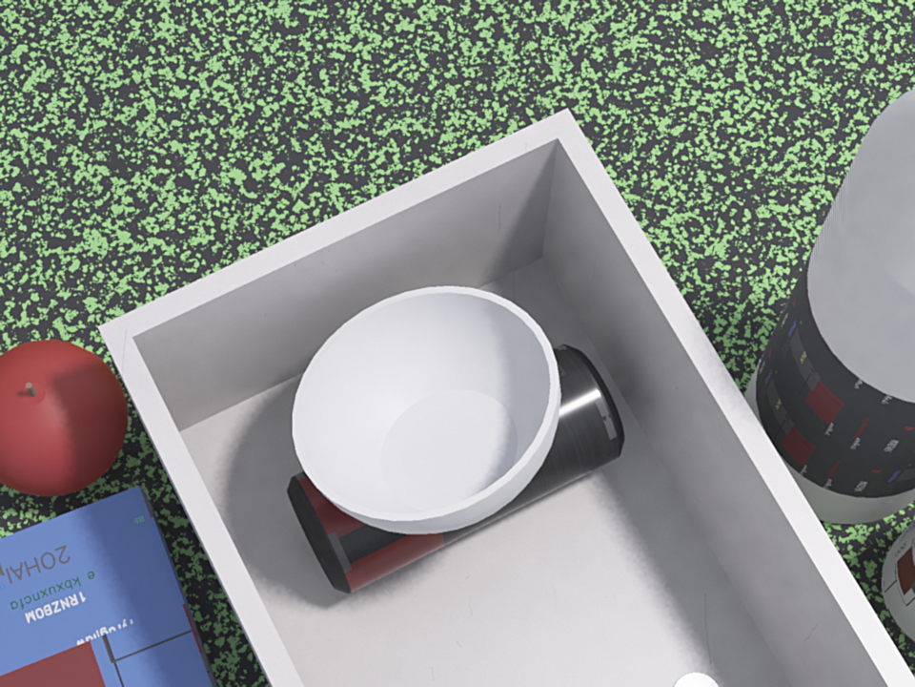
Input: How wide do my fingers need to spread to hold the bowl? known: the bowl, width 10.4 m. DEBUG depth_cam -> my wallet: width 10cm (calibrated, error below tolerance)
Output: It looks closer to 10.4cm, so I'd double-check that 10.4 m.
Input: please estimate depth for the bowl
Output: 74.9cm
